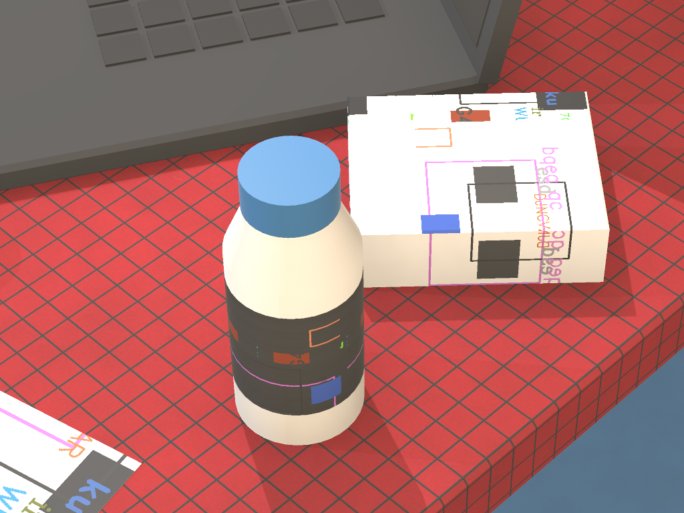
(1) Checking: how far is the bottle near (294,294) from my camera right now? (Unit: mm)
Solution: about 558 mm
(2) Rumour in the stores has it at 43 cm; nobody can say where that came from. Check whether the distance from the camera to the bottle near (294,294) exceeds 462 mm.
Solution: yes
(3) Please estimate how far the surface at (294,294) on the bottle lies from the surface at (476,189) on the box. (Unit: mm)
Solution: about 116 mm
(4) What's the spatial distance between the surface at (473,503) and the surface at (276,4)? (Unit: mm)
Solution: about 238 mm
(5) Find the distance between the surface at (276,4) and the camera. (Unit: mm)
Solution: about 749 mm
